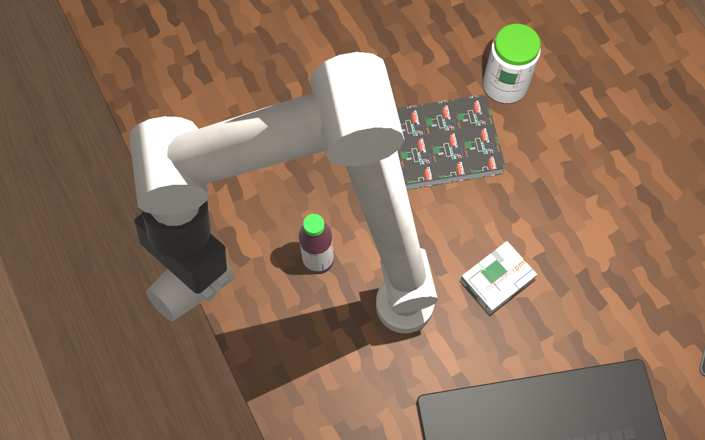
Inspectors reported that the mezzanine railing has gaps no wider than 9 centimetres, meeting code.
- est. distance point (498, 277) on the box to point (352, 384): 28 centimetres
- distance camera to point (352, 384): 133 centimetres
